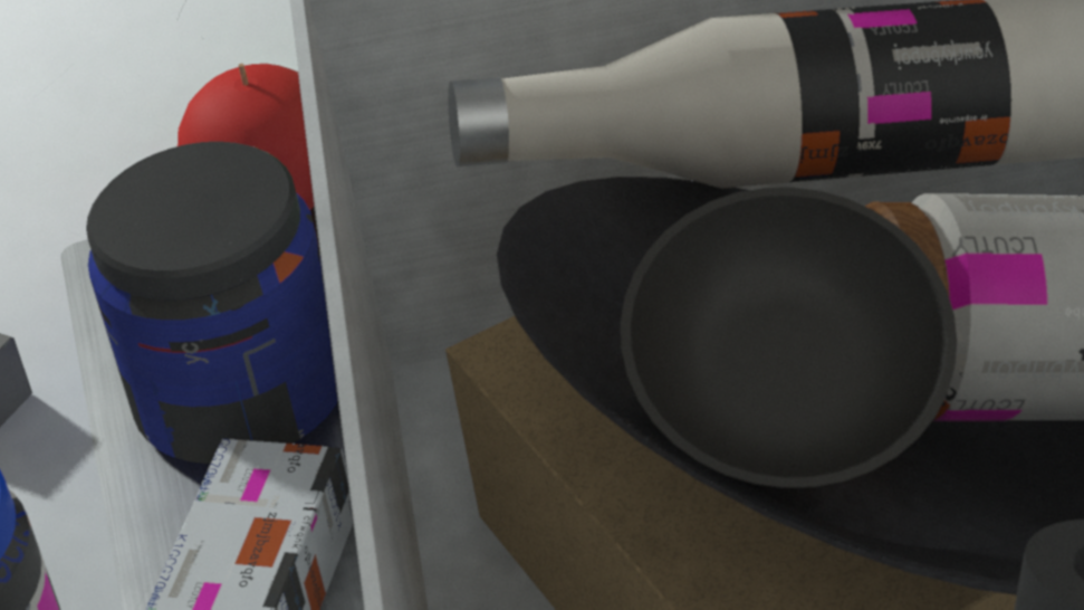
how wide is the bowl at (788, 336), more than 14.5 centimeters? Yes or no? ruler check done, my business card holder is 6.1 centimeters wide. No
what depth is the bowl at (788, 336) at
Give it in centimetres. Roughly 80.1 centimeters
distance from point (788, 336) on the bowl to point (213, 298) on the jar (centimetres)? Roughly 26.6 centimeters
